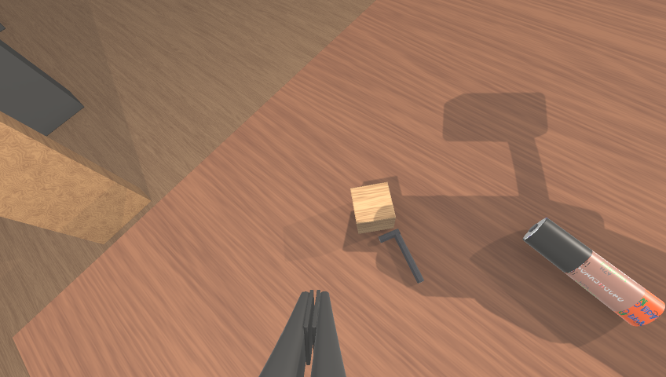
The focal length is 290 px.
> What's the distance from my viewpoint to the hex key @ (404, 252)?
0.204 m
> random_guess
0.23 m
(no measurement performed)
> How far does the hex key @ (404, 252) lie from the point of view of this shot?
0.204 m
